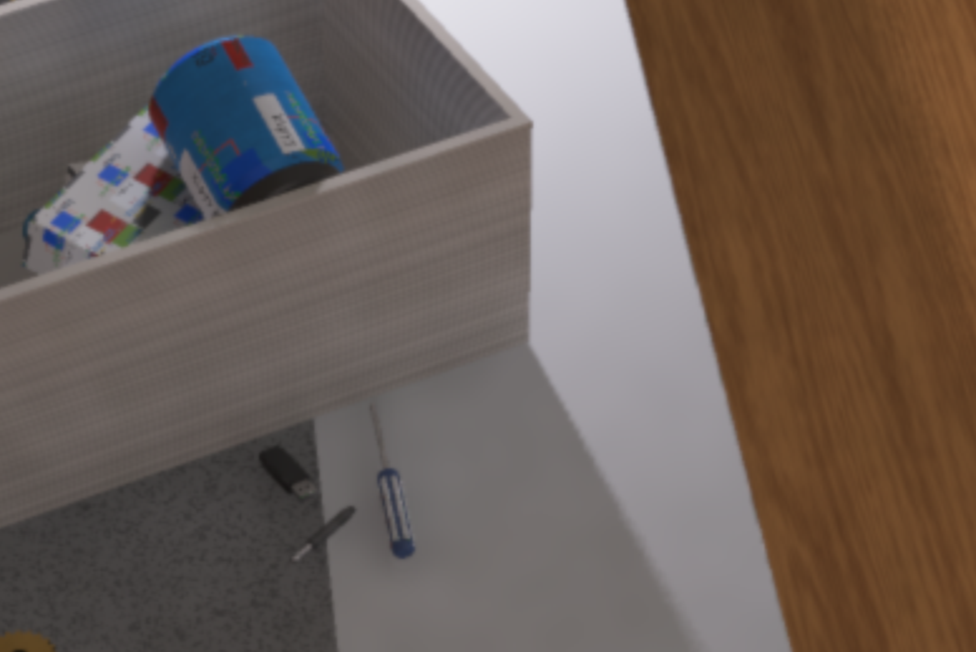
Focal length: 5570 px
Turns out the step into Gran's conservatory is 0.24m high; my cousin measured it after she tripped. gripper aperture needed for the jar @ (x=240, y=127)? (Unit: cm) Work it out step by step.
Distance from the camera: about 330.9 cm
Endpoints: (177, 162), (299, 93)
Size in the image = sqrt((299 - 177)^2 + (162 - 93)^2) = 140 px
Physical size = distance from the camera * size in the image / focal length = 330.9 * 140 / 5570 = 8.3 cm
